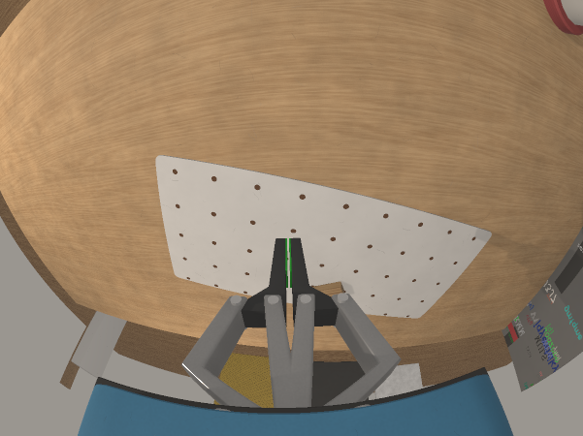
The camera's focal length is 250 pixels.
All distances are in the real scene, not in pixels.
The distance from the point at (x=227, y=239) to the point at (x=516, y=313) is 77.5 centimeters.
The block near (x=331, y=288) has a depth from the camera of 37.6 centimeters.
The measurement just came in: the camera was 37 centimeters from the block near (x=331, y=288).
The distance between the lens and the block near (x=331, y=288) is 37 centimeters.
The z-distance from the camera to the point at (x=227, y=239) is 34.2 centimeters.
